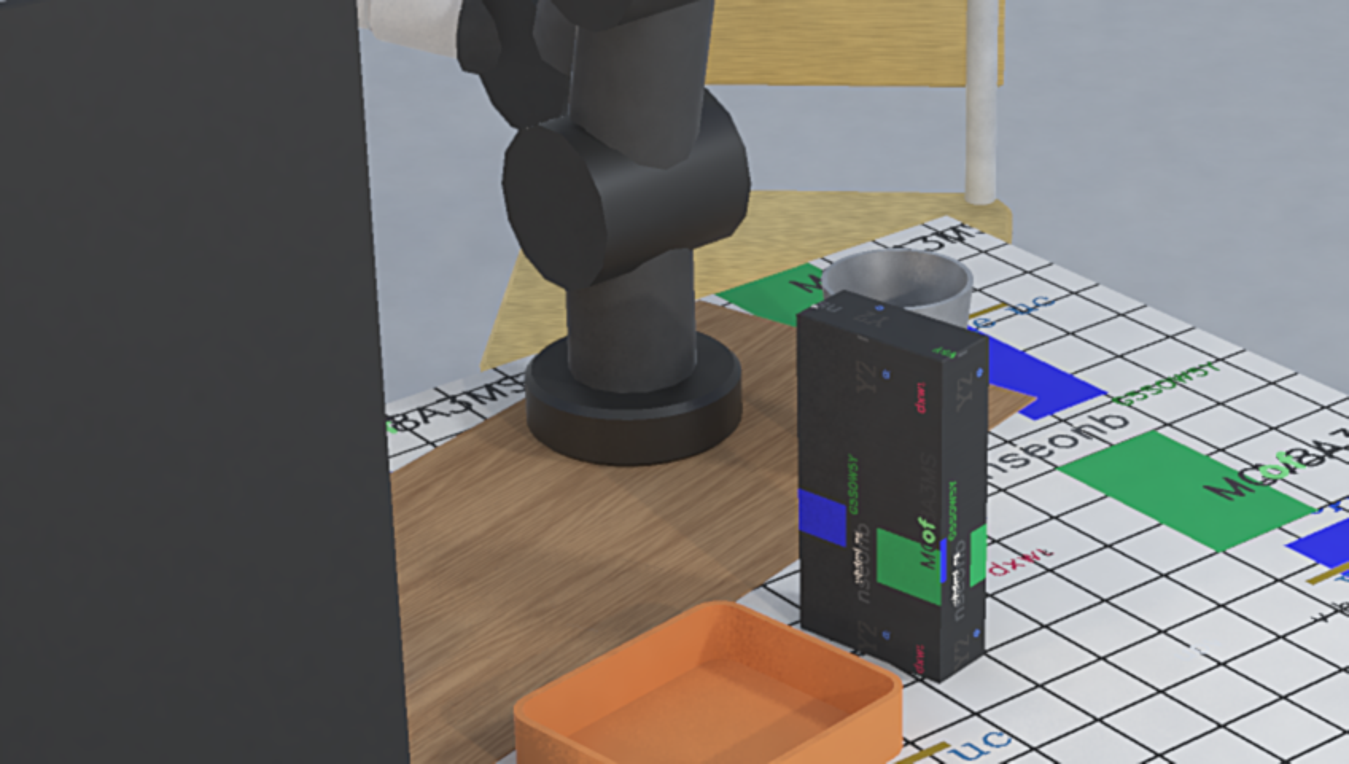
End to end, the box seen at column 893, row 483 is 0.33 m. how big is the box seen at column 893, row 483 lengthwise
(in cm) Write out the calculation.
Actual span = 33.0 cm (from the question)
So the length is 33.0 cm.
